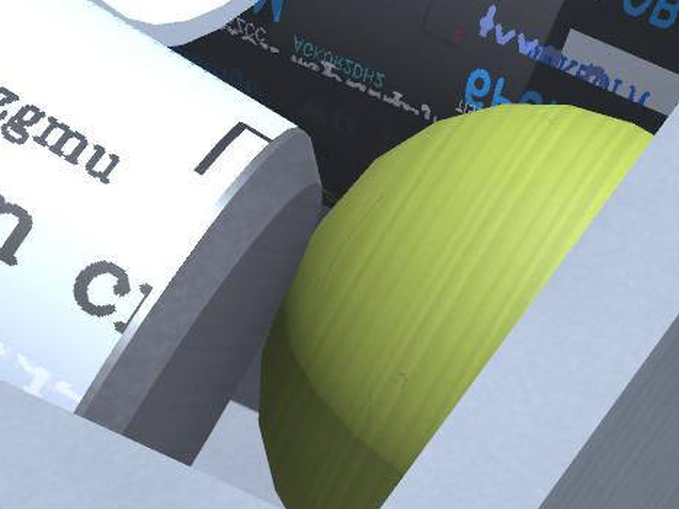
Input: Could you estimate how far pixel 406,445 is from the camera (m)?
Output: 0.877
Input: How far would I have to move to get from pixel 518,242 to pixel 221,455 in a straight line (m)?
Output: 0.095
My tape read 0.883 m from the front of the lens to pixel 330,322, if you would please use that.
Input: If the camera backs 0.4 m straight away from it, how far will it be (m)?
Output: 1.283
